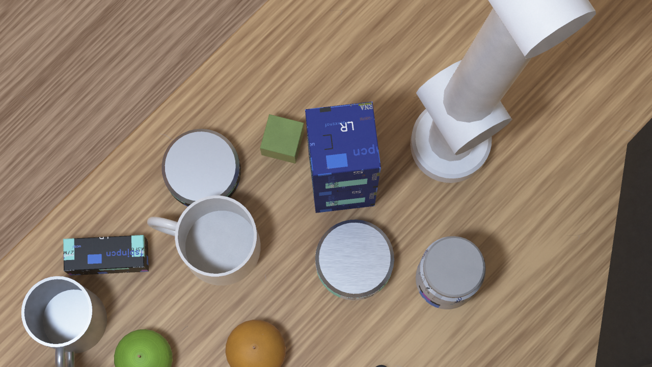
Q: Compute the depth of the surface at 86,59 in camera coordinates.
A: roughly 8.1 feet
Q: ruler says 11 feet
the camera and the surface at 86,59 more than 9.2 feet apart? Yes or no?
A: yes
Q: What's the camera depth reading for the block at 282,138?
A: roughly 7.3 feet
